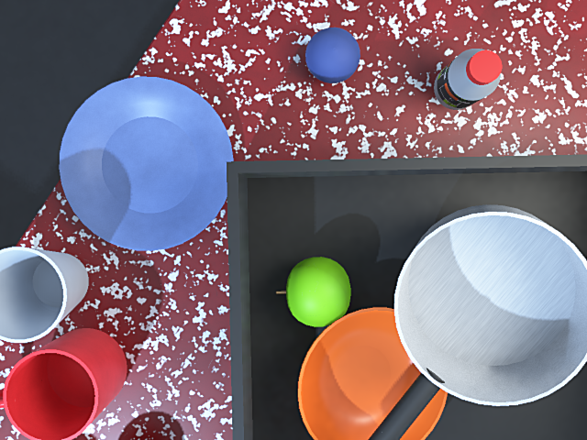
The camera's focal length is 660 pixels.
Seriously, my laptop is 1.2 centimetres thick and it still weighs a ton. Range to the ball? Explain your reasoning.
True span ≈ 5.5 cm
Endpoints: (305, 55), (359, 55)
Span in pixels = 359 - 305 = 54 px
Distance from the camera = focal length · true span / span in pixels = 660 · 5.5 / 54 = 67.2 cm
